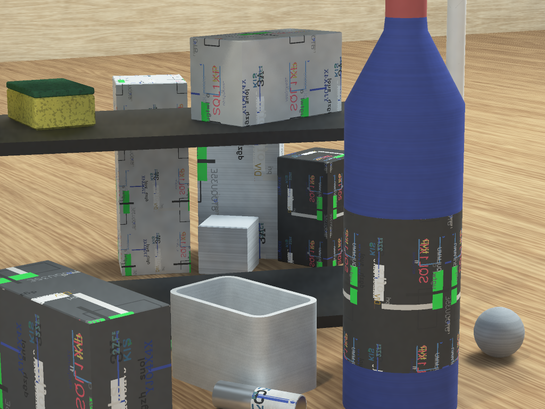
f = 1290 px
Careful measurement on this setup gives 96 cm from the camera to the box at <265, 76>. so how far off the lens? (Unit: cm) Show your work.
Distance ≈ 96.0 cm (your figure)
There's nothing to calculate: the depth is 96.0 cm.
